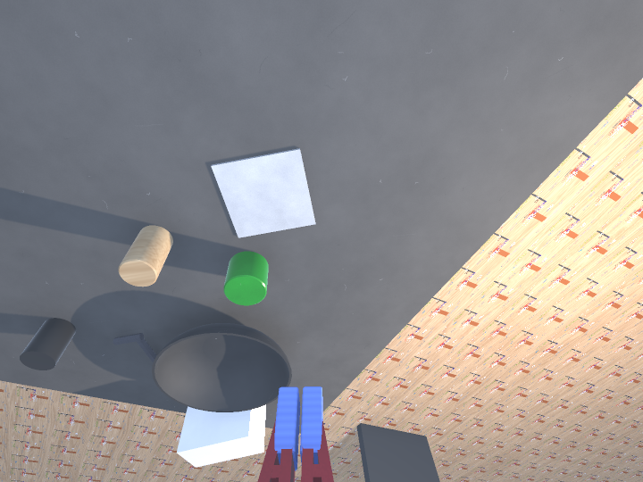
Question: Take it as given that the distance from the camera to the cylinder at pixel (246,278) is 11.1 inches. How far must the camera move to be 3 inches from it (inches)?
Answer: 8.1 inches

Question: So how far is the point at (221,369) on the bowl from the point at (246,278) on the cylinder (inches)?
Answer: 6.8 inches

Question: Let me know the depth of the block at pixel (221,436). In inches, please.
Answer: 15 inches

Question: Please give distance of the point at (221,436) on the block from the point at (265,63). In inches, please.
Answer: 14.5 inches

